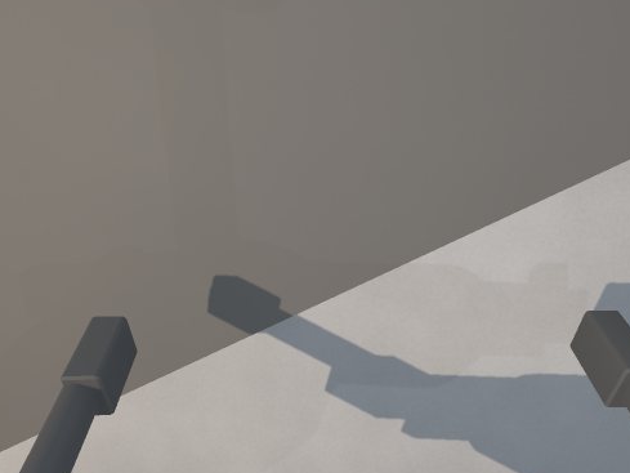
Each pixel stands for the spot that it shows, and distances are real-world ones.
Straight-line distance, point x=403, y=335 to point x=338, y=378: 2 cm.
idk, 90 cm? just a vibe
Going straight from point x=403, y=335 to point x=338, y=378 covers 2 cm.
